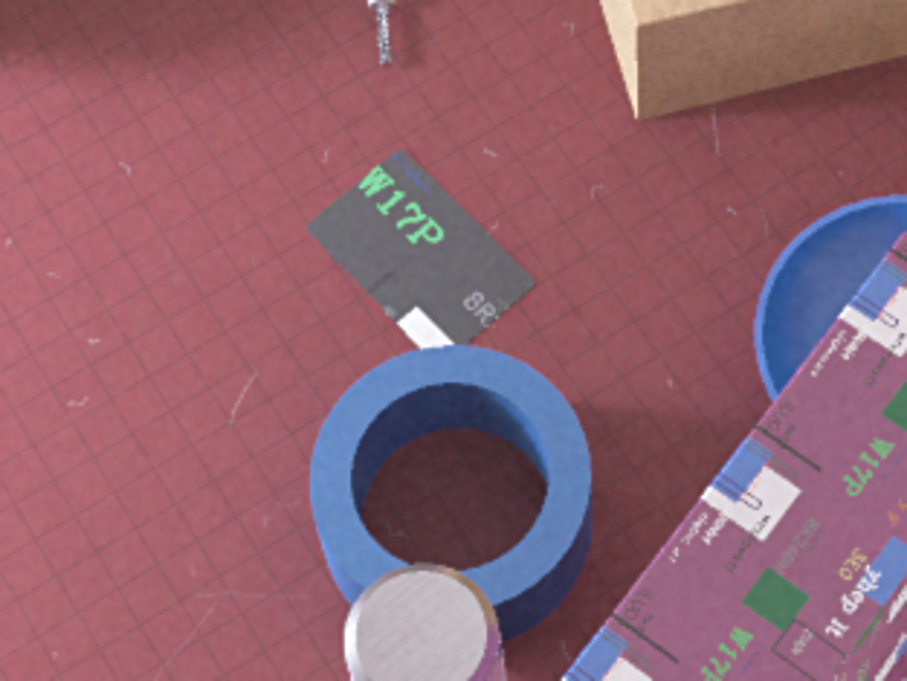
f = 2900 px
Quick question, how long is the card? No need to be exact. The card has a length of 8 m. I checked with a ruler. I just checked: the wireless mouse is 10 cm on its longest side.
That 8 m doesn't fit this picture. I'd estimate 8 cm.
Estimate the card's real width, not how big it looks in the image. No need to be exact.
5 cm.
